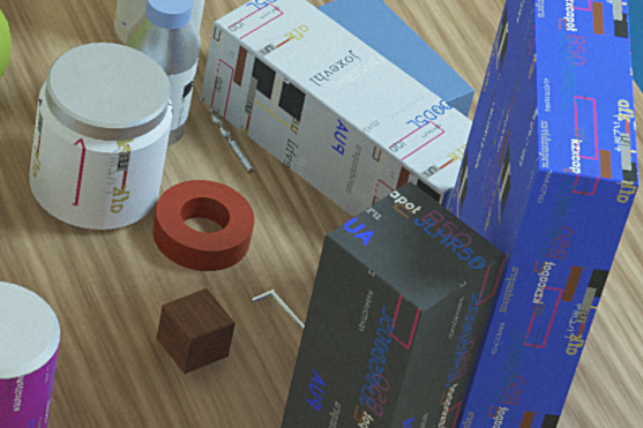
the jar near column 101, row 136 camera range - 5.7 ft
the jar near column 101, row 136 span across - 0.3 ft
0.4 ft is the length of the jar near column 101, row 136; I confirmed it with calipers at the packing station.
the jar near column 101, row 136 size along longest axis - 0.4 ft
